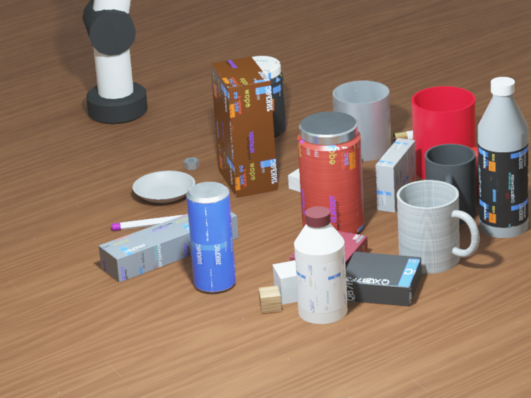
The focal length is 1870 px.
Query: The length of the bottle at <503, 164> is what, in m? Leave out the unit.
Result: 0.21
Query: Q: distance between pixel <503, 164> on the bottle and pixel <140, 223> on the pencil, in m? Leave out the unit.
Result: 0.49
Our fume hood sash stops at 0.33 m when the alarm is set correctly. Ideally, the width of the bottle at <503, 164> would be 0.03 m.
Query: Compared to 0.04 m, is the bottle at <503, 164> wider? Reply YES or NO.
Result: YES
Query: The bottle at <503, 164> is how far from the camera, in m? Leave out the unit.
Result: 2.4
